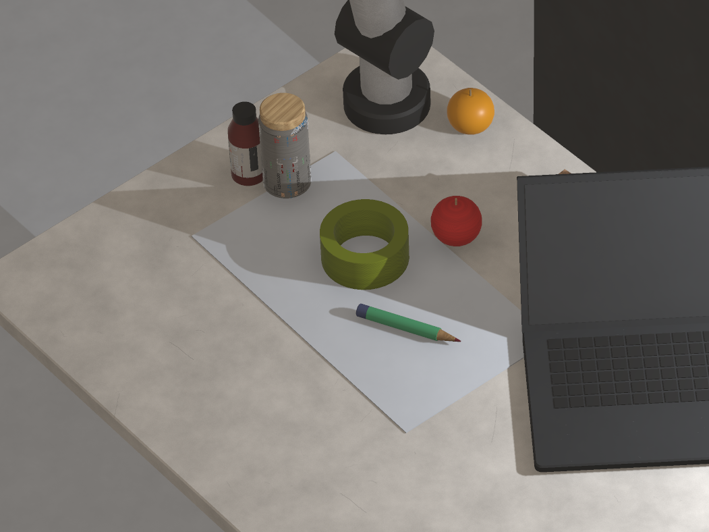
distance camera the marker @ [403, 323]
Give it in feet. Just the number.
13.9
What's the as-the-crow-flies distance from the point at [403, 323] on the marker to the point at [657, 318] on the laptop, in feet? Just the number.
1
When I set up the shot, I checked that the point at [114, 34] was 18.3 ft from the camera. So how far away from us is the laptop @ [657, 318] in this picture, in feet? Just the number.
13.8
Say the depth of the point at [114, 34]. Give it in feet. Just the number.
18.3
